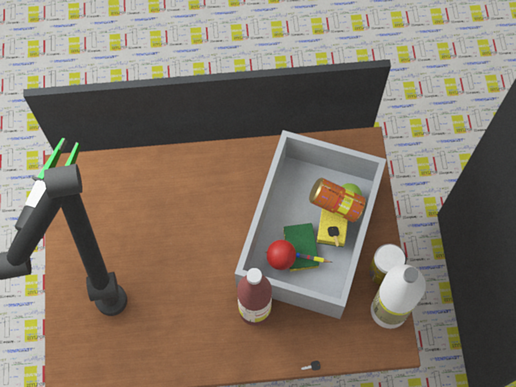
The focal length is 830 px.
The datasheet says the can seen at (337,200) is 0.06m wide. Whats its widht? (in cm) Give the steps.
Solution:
True size = 6.0 cm (your figure)
No estimate is needed, so the answer is 6.0 cm.
